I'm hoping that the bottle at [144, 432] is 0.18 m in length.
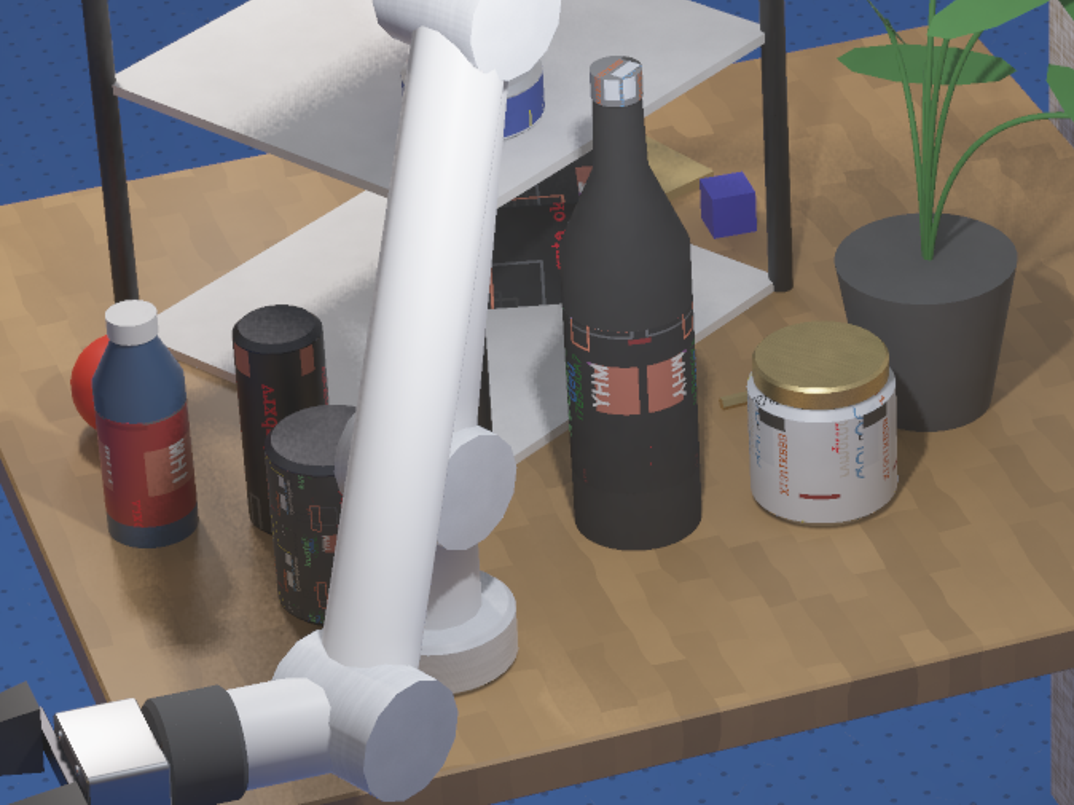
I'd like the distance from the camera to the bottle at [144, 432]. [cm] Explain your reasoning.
Real size ≈ 15.3 cm
Opposite edges: (129, 300), (155, 547)
Size in pixels = √((155 - 129)² + (547 - 300)²) = 248 px
Focal length ≈ 5130 px
Depth = focal length · real size / size in pixels = 5130 · 15.3 / 248 = 316.5 cm
